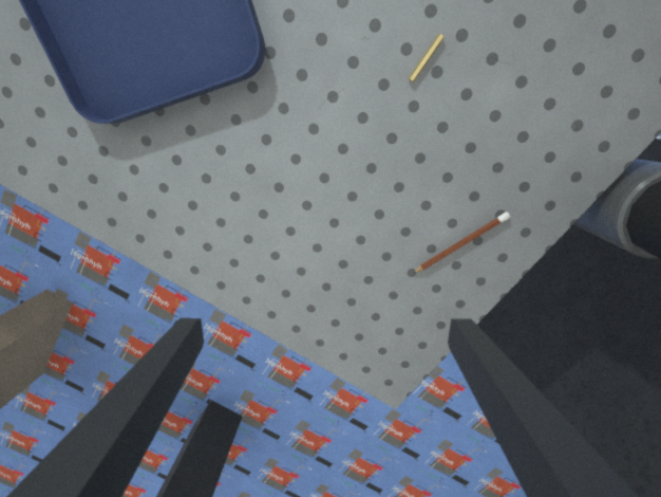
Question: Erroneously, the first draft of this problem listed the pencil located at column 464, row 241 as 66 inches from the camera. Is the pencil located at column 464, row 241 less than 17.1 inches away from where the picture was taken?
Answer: Yes.

